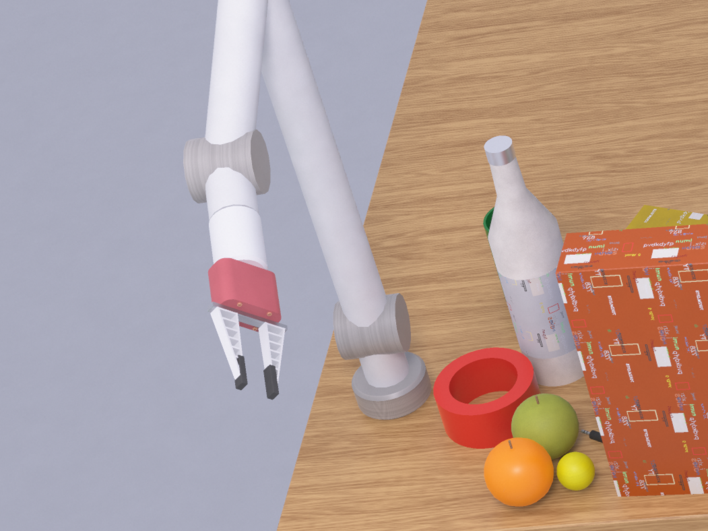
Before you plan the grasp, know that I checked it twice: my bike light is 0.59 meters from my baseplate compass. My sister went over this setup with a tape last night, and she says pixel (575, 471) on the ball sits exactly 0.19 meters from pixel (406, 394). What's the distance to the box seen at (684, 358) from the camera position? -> 2.08 meters
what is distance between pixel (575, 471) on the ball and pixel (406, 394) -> 0.19 meters
